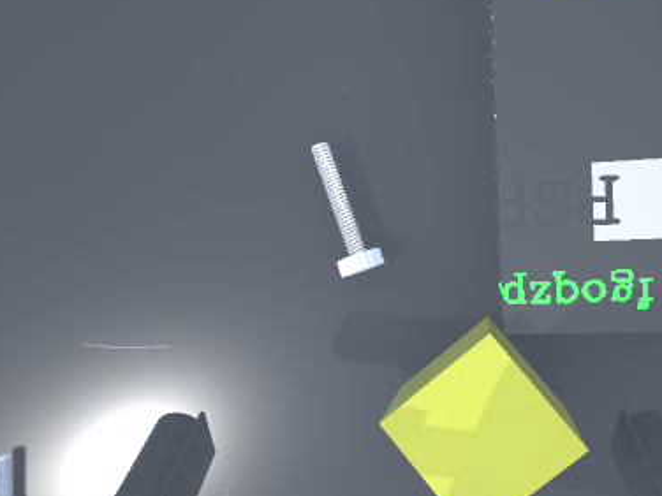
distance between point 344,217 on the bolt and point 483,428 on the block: 63 mm
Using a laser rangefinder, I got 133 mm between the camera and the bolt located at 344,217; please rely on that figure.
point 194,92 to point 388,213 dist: 67 mm
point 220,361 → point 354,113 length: 80 mm
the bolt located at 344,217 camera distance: 133 mm
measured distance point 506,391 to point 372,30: 101 mm
